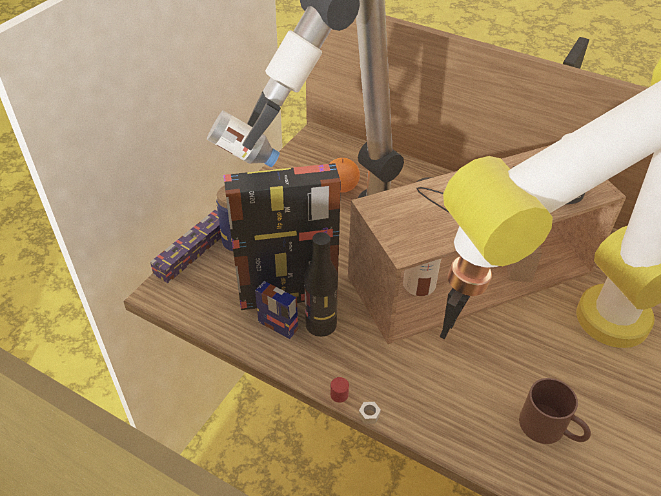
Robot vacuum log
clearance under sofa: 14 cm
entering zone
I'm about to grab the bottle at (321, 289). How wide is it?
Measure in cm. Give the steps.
Depth ≈ 117.1 cm
Opposite edges: (305, 284), (337, 284)
Size in pixels = 337 − 305 = 32 px
Focal length ≈ 670 px
Real size = depth × size in pixels ÷ focal length = 117.1 × 32 ÷ 670 = 5.6 cm
